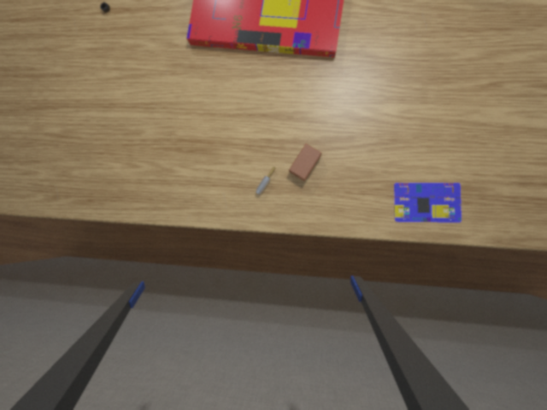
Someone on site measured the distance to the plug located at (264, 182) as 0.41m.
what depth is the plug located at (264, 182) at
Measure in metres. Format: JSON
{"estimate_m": 0.41}
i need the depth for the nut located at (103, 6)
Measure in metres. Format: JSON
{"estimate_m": 0.468}
